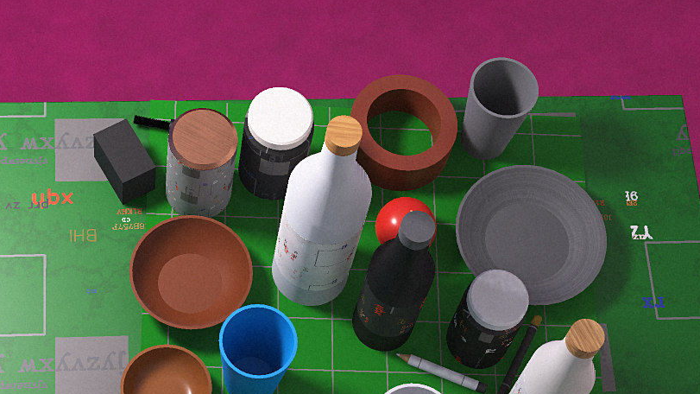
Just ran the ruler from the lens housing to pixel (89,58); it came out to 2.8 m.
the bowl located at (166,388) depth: 1.6 m.
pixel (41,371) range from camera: 1.6 m.
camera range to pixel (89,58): 2.8 m.
